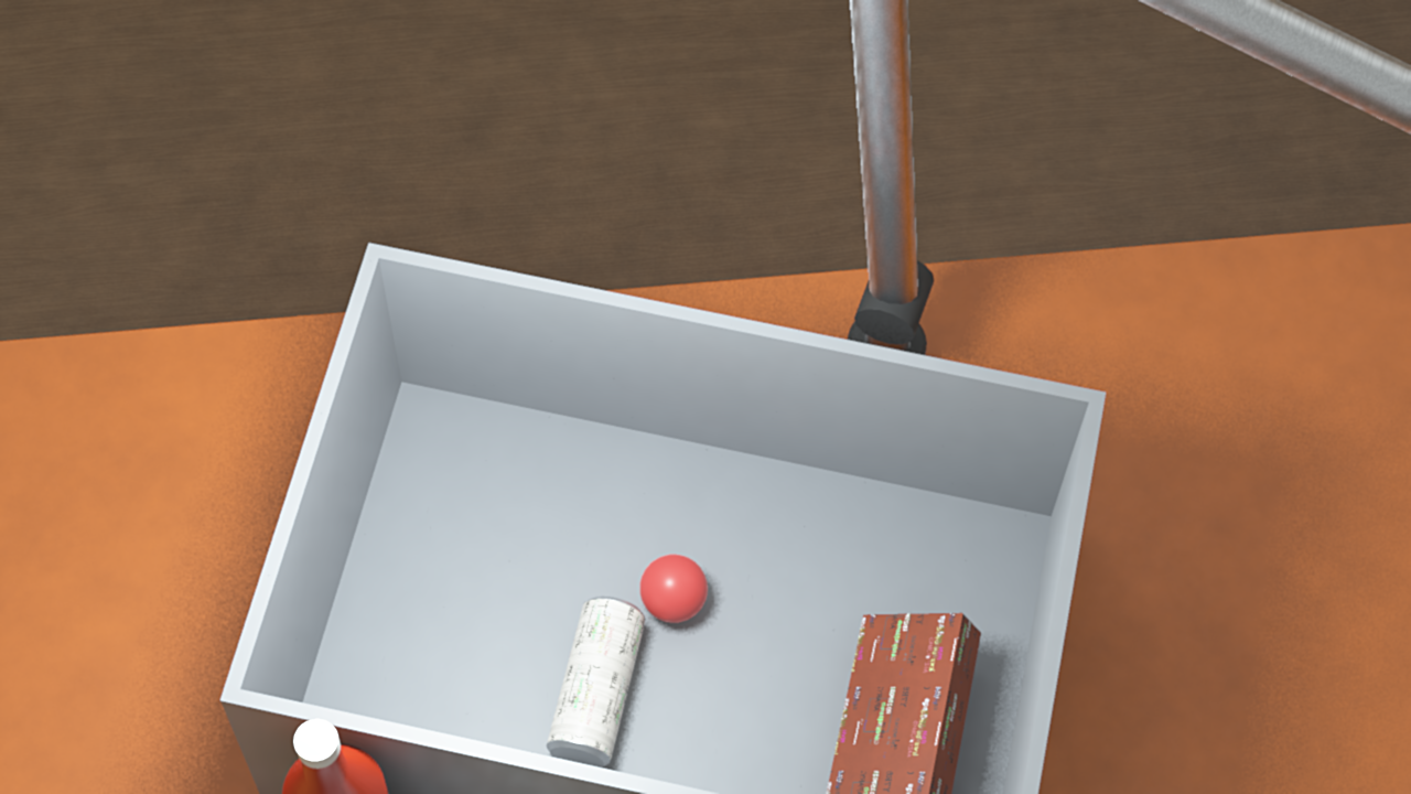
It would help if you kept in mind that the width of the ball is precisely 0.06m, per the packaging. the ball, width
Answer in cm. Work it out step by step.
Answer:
True span = 6.0 cm (given)
So the width is 6.0 cm.
